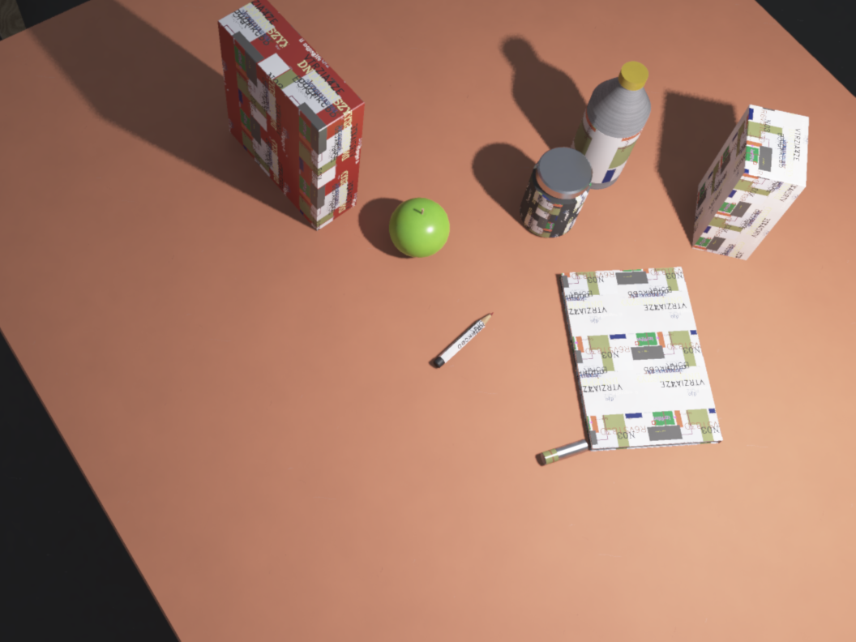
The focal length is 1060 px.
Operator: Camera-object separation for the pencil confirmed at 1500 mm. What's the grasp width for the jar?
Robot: 82 mm
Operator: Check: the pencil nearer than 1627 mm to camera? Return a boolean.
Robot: true
